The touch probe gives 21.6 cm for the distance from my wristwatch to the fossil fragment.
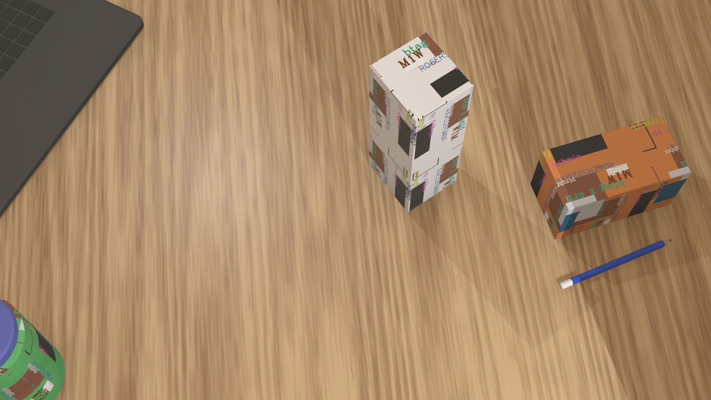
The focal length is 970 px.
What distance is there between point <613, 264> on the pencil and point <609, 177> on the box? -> about 9.7 cm
